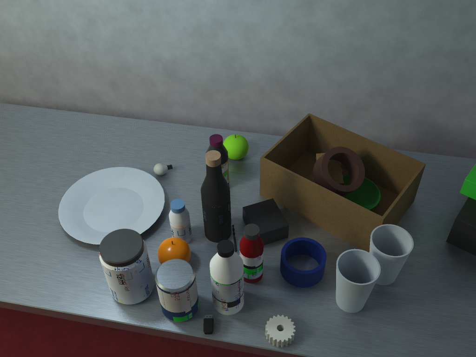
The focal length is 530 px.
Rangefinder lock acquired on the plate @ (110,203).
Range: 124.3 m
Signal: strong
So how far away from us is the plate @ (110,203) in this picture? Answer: 124.3 m can't be right. It looks like about 124.3 centimetres.
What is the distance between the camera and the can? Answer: roughly 94.9 centimetres
